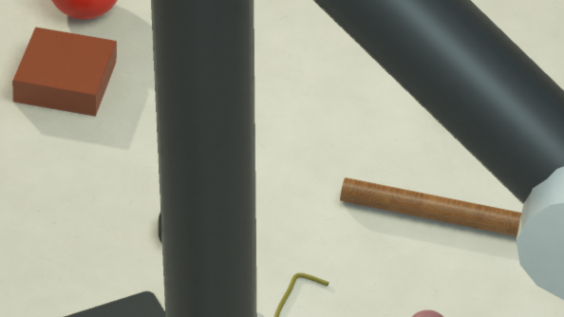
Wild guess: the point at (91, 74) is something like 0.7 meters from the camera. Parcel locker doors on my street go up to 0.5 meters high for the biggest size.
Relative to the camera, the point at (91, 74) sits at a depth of 2.7 meters.
